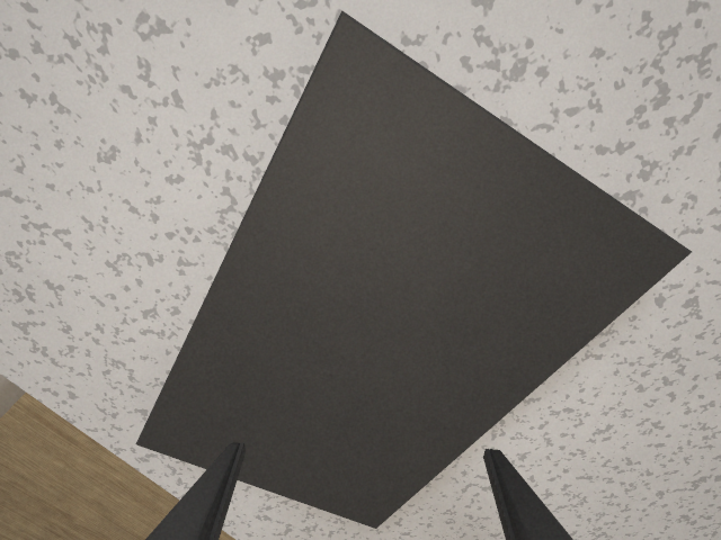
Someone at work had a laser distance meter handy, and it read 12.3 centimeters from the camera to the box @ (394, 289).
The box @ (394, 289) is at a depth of 12.3 centimeters.
